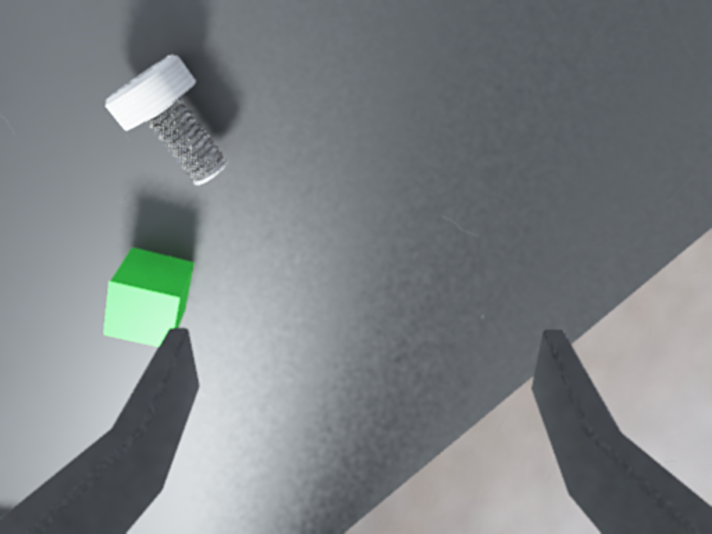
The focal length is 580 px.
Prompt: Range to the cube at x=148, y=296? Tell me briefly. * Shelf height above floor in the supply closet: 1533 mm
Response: Estimated at 235 mm.

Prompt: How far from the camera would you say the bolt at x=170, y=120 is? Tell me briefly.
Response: The depth is 203 mm.

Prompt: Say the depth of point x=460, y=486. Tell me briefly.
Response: About 567 mm from the camera.

